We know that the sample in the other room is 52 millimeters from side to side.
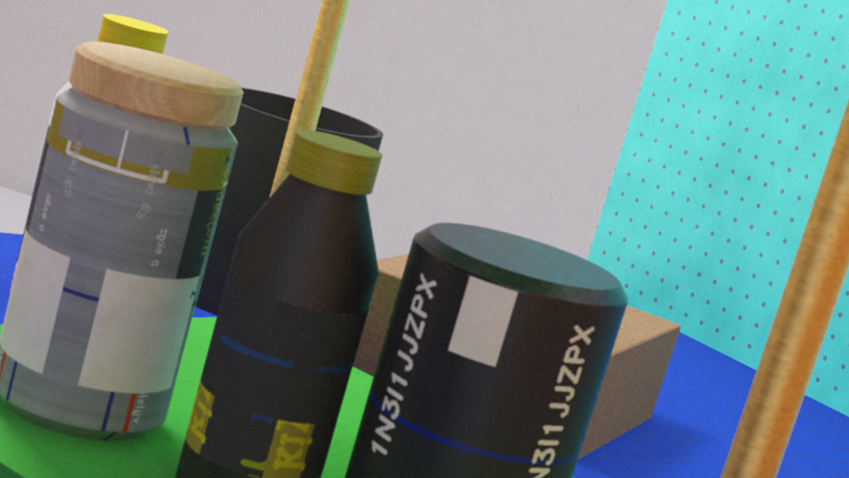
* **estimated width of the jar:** 63 millimeters
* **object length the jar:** 137 millimeters
